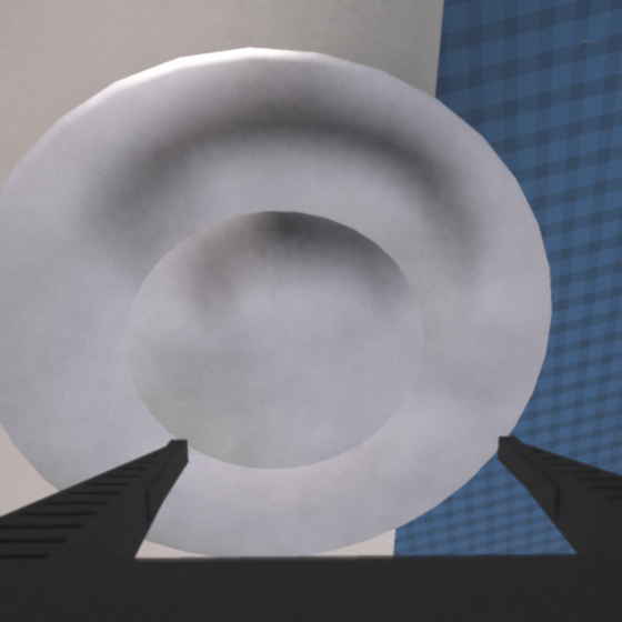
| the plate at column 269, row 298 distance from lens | 16.7 centimetres |
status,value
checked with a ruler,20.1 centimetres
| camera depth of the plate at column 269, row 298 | 20.1 centimetres |
